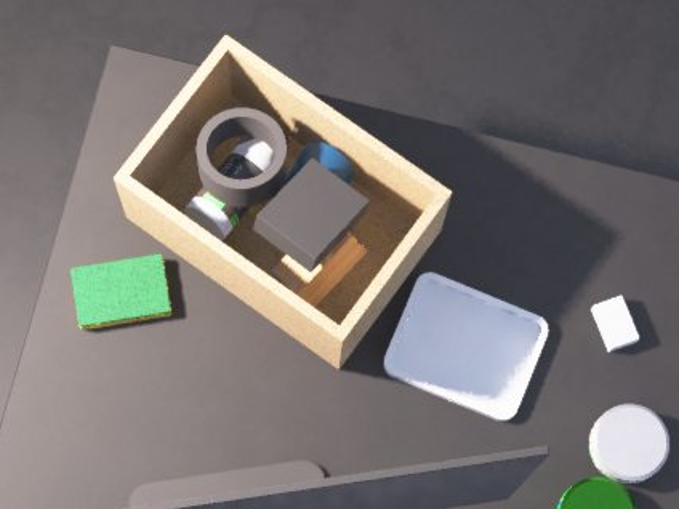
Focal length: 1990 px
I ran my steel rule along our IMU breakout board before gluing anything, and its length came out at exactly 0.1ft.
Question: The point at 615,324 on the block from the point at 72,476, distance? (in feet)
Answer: Around 2.1ft.

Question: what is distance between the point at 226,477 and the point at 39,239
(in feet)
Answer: Straight line: 3.4ft.

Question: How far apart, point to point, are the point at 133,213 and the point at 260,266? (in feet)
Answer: The distance is about 0.5ft.

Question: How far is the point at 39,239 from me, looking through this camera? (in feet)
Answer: I'd say 10.3ft.

